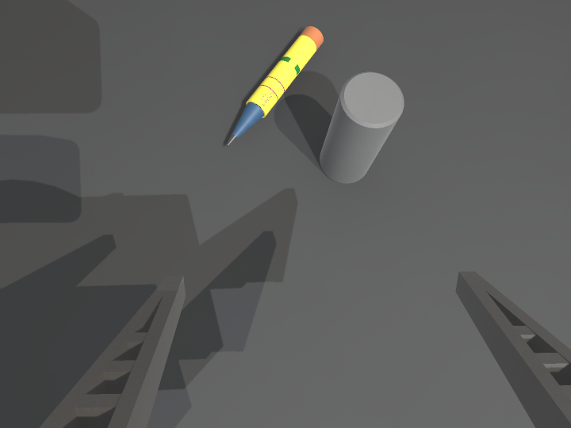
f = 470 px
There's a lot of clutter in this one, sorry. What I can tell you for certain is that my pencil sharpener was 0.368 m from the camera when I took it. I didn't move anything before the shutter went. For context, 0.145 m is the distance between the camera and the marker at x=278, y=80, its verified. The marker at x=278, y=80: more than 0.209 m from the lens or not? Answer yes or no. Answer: no
